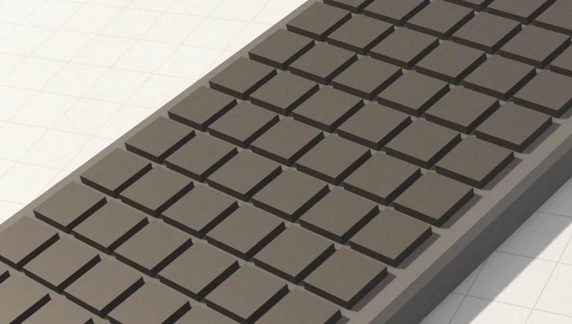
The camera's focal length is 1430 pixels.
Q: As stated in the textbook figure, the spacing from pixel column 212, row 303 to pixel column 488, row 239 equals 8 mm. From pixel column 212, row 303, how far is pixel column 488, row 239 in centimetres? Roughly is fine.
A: I think there's been a mix-up: it looks like 8 centimetres, not 8 mm.
